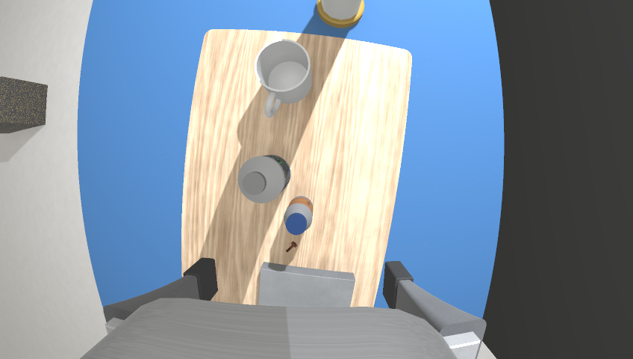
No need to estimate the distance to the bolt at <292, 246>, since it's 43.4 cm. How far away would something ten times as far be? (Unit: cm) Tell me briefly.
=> It works out to 434 cm.
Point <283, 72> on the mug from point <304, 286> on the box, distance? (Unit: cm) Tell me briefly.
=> Straight line: 32.7 cm.
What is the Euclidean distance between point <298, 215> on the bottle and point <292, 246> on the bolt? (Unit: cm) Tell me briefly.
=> It comes to 11.9 cm.
